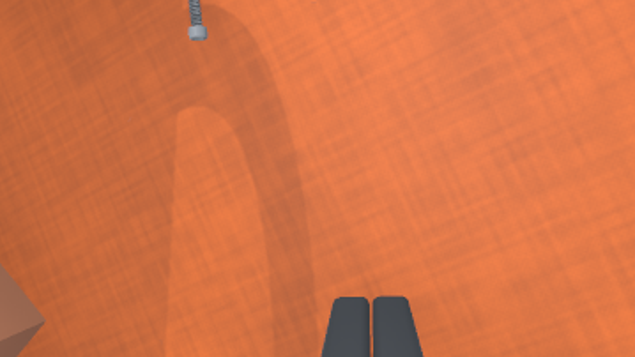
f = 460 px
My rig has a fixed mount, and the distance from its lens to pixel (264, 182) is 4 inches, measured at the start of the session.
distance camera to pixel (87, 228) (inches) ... 4.7
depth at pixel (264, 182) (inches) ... 4
